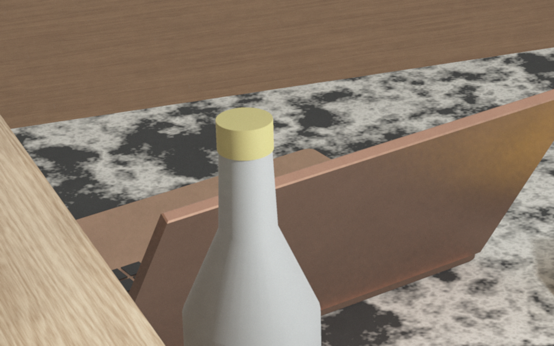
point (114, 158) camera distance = 163 cm.
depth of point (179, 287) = 120 cm.
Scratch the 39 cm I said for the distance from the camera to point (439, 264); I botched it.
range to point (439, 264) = 142 cm.
